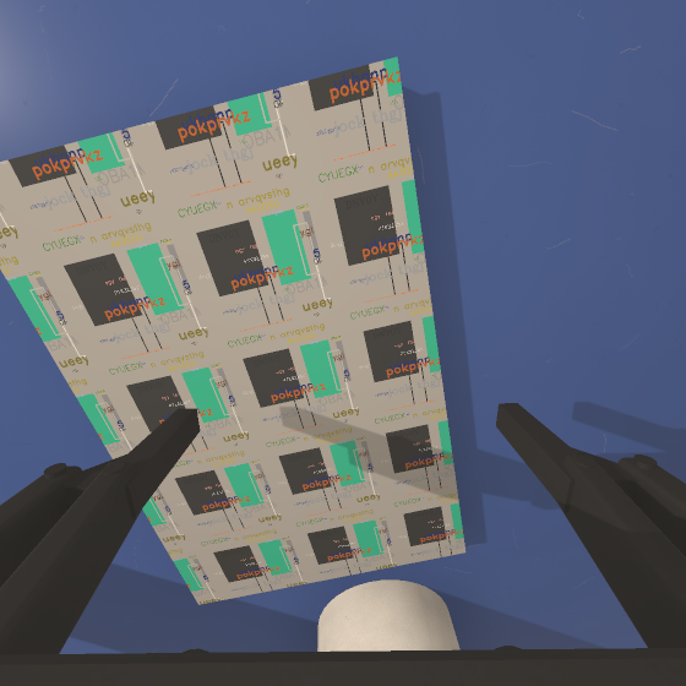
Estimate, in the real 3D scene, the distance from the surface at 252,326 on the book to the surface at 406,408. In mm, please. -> They're about 77mm apart.
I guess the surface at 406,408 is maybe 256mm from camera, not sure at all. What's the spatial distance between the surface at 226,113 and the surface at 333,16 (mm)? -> I'd say 49mm.
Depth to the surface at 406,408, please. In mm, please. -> That's 156mm.
